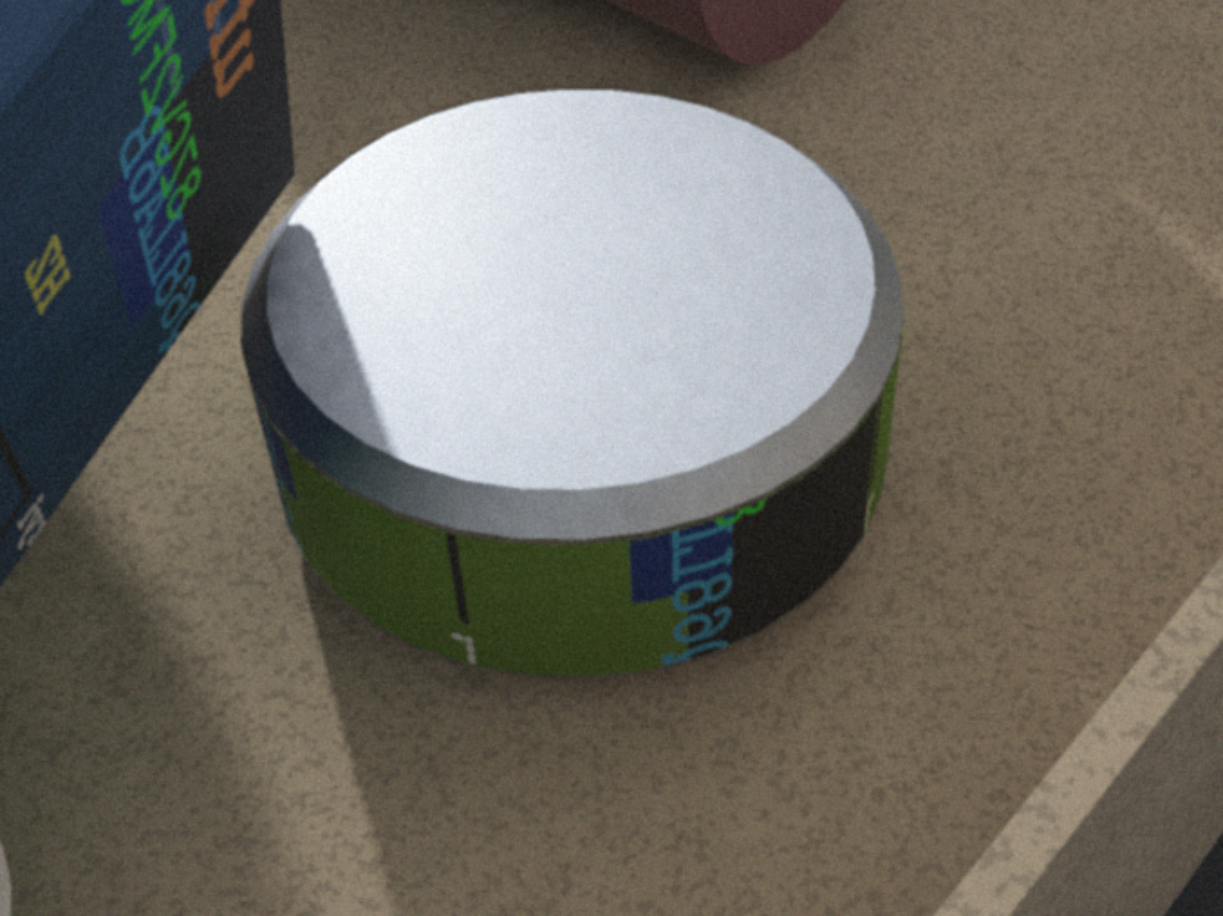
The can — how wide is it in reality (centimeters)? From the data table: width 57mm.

5.7 centimeters

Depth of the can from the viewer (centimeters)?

around 15.4 centimeters

